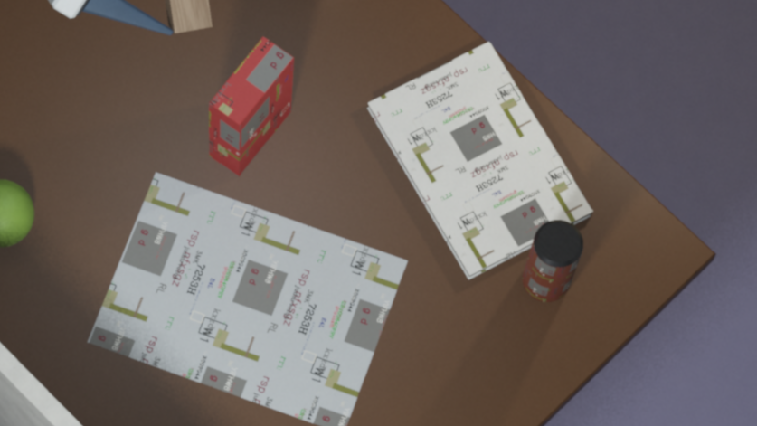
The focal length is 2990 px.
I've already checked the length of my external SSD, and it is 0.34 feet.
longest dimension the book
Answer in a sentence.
The true length of the book, not its pixel size, is 0.8 feet.
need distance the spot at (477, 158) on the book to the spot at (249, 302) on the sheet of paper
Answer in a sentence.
A string stretched from the spot at (477, 158) on the book to the spot at (249, 302) on the sheet of paper would measure 1 foot.
